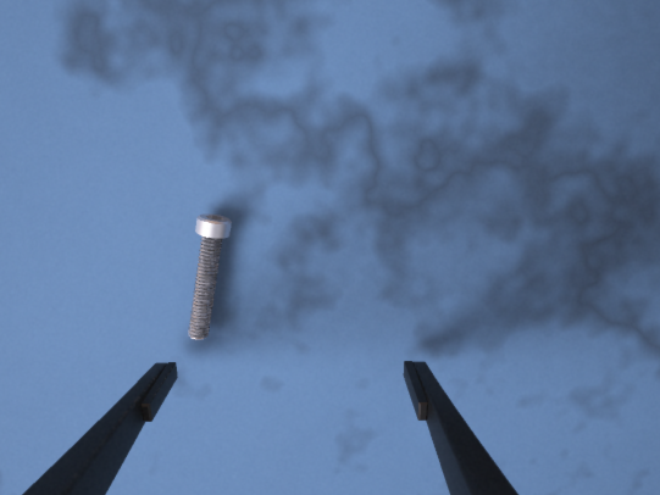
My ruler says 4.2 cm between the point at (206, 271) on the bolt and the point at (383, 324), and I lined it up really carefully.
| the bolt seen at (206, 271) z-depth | 8.8 cm |
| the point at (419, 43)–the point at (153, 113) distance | 5.6 cm |
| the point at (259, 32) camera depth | 8.1 cm |
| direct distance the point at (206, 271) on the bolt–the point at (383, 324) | 4.2 cm |
